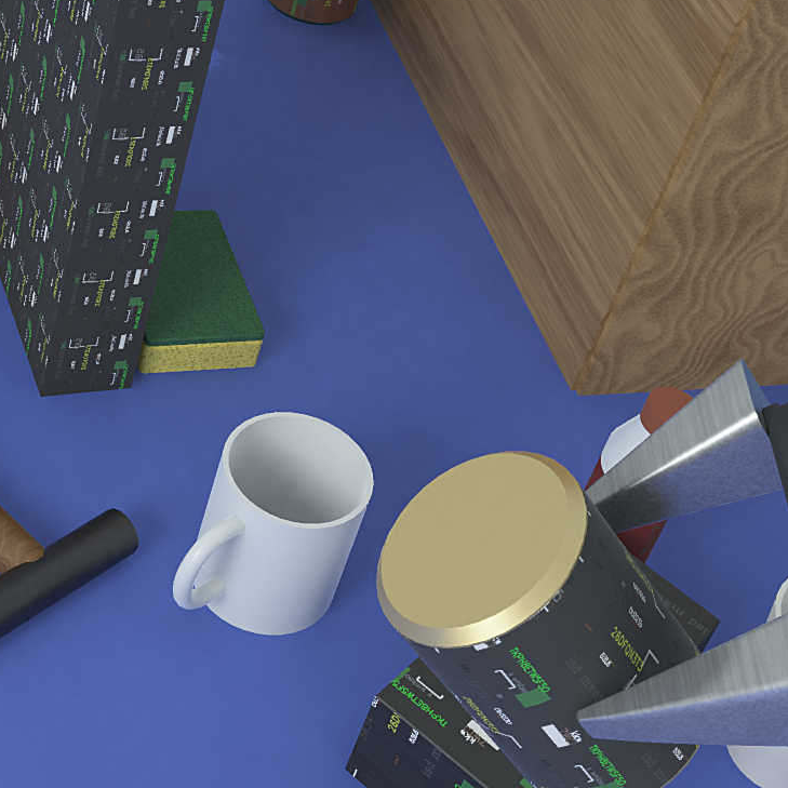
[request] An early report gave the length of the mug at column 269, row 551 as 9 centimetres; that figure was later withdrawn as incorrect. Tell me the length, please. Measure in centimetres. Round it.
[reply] 12 centimetres
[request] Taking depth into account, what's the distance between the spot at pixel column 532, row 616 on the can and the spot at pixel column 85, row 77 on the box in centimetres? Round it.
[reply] 48 centimetres
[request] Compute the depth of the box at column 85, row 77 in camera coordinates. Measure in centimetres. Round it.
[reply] 97 centimetres
